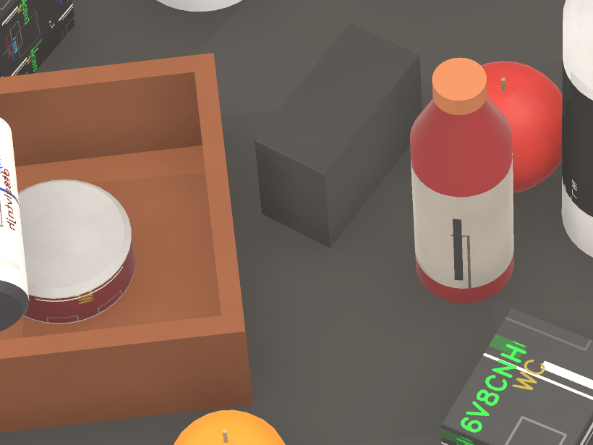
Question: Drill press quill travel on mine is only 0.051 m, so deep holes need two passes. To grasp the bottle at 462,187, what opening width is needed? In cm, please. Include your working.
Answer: Distance from the camera ≈ 220.5 cm
Endpoints: (411, 181), (512, 179)
Apparent size = sqrt((512 - 411)^2 + (181 - 179)^2) = 101 px
Focal length ≈ 3910 px
Actual size = distance from the camera * apparent size / focal length = 220.5 * 101 / 3910 = 5.7 cm
